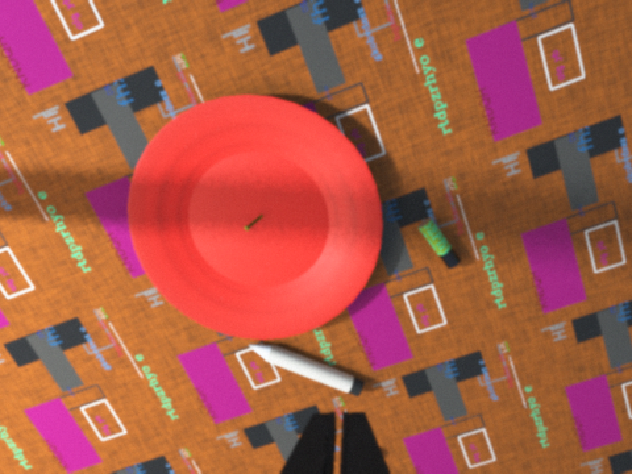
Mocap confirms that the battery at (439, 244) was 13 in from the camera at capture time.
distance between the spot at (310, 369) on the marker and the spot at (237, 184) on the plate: 6 in
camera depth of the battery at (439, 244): 13 in
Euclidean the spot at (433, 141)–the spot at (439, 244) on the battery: 2.9 in
